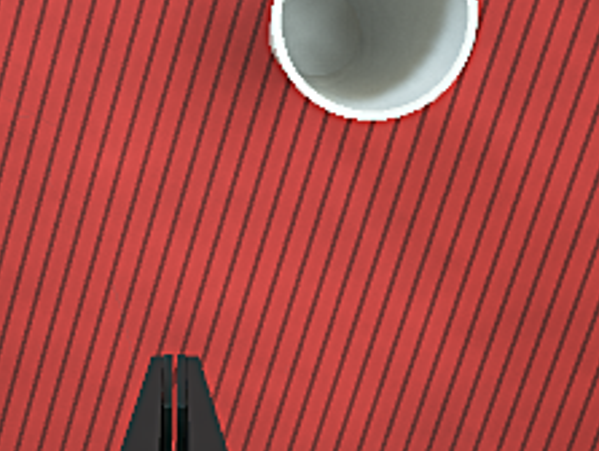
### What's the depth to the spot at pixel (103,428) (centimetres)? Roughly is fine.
35

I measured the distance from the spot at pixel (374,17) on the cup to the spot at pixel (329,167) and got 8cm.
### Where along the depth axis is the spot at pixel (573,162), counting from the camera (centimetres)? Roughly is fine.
35

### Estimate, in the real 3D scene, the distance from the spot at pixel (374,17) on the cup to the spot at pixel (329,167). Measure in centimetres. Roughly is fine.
8

